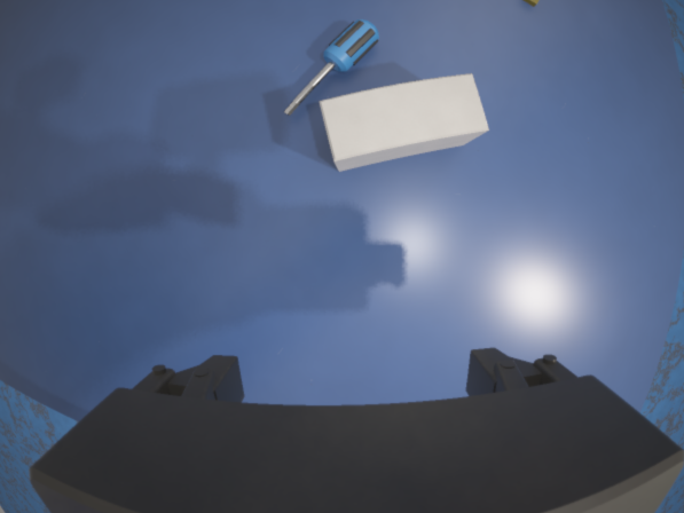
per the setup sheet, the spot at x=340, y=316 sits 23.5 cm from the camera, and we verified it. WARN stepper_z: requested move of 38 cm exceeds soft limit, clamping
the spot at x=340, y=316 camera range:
23.5 cm.
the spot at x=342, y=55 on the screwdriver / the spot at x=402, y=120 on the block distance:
7.1 cm.
